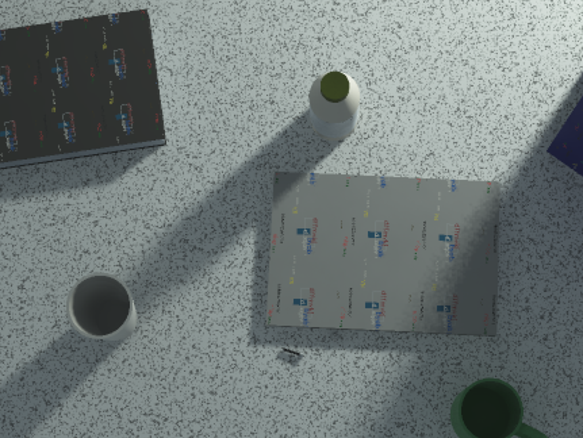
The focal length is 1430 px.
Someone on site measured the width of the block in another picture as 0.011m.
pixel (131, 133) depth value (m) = 1.55
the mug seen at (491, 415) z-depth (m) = 1.51
